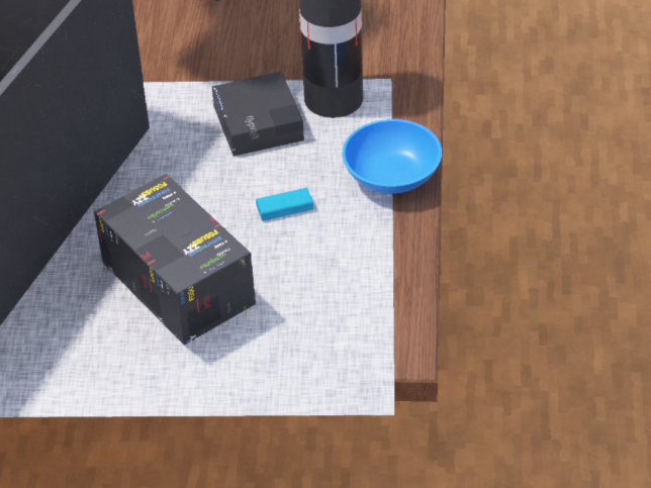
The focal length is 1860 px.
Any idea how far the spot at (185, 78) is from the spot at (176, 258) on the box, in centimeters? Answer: 34
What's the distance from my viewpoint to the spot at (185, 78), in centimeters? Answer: 192
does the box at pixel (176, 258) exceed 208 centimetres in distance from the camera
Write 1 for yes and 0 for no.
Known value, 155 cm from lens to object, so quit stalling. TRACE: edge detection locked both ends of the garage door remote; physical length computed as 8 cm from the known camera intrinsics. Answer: 0
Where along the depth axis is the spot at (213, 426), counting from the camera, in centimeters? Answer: 232
